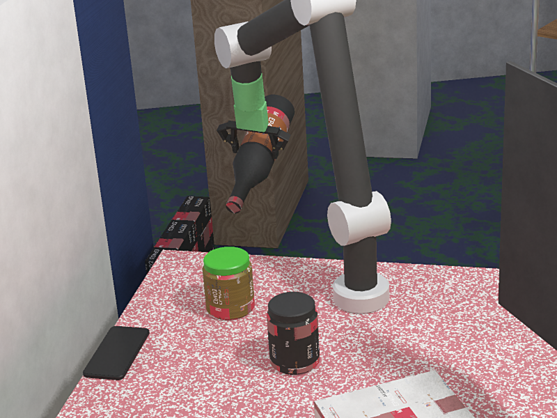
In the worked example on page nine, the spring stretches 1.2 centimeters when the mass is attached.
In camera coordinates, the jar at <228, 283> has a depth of 192 centimeters.
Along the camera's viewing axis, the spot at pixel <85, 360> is 216 centimeters out.
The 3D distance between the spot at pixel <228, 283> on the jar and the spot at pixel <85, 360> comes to 40 centimeters.
